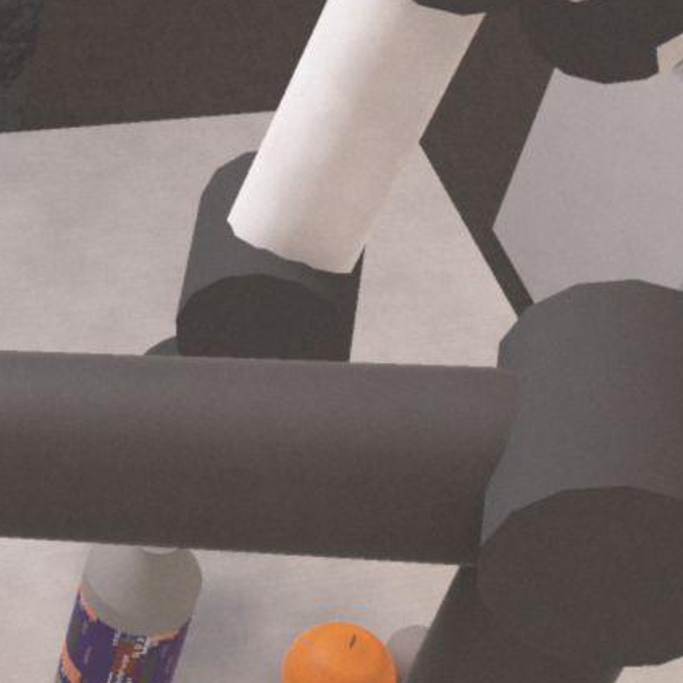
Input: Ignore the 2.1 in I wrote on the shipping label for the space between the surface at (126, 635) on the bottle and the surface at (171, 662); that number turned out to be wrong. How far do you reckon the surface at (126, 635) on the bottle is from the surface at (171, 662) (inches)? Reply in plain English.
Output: They're about 1.9 in apart.
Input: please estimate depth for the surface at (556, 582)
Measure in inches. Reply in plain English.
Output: Depth: 34.1 in.
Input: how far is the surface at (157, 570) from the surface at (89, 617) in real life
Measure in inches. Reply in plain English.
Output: Roughly 2.2 in in a straight line.
